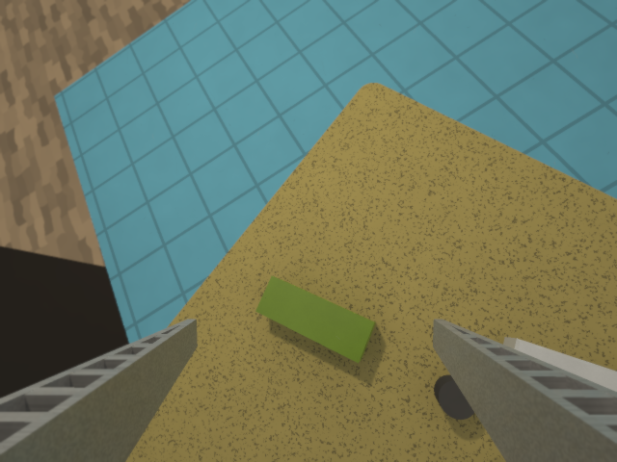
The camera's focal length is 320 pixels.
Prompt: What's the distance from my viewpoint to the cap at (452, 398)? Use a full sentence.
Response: The depth of the cap at (452, 398) is 193 millimeters.

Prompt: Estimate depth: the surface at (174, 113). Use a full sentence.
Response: The distance from the camera to the surface at (174, 113) is 339 millimeters.

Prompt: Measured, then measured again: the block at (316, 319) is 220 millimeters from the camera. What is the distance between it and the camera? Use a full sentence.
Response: The depth at the block at (316, 319) is 220 millimeters.

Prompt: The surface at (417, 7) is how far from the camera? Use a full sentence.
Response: The surface at (417, 7) is at a depth of 298 millimeters.

